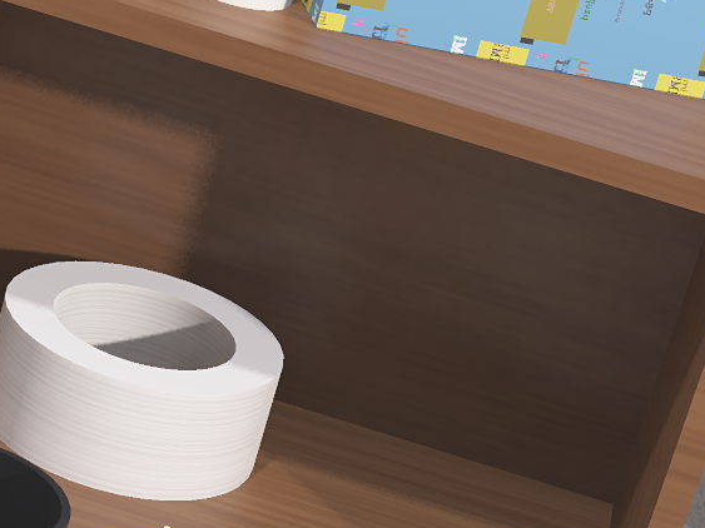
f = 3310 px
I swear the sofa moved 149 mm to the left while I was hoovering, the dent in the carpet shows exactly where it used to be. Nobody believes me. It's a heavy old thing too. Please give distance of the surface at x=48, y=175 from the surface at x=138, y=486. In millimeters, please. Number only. 166
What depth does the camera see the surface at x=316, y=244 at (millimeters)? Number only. 1389
